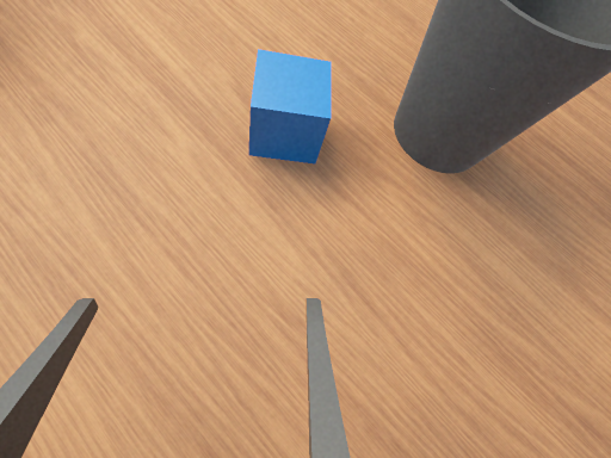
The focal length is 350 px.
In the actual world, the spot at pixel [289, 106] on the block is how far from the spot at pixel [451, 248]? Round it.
approximately 12 centimeters
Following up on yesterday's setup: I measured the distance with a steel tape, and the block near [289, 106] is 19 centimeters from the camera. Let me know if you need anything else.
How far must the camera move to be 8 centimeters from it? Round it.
11 centimeters
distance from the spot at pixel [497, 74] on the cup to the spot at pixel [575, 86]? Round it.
approximately 4 centimeters
